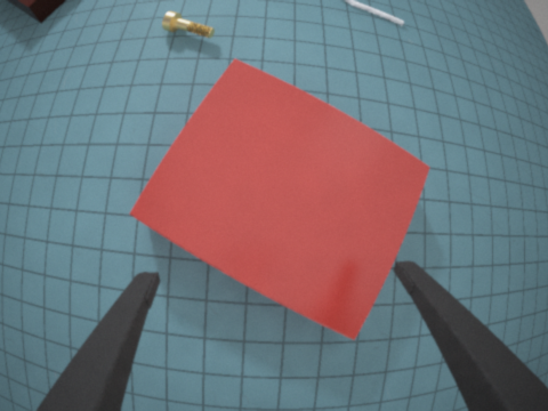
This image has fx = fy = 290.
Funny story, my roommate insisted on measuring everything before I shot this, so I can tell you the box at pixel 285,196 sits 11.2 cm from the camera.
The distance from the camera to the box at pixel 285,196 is 11.2 cm.
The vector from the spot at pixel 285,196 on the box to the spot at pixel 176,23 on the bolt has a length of 12.1 cm.
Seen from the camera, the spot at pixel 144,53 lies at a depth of 14.3 cm.
